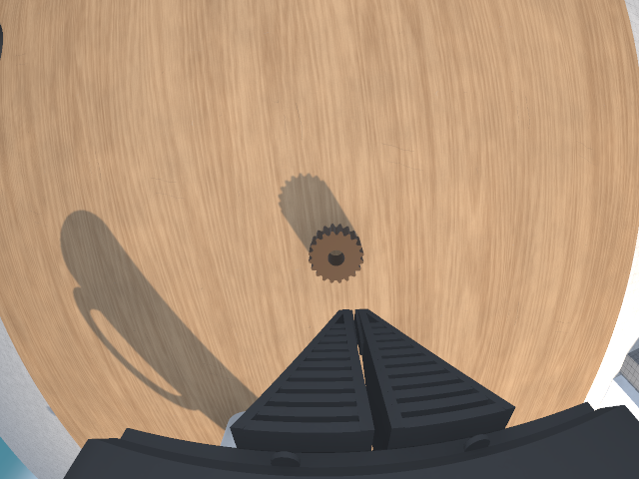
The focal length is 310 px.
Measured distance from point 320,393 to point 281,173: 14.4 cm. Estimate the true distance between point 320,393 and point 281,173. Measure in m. It's 0.144 m, as stated.
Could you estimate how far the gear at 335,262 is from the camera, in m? The depth is 0.186 m.
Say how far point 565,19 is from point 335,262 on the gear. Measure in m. Straight line: 0.249 m.
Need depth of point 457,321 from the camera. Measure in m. 0.21 m.
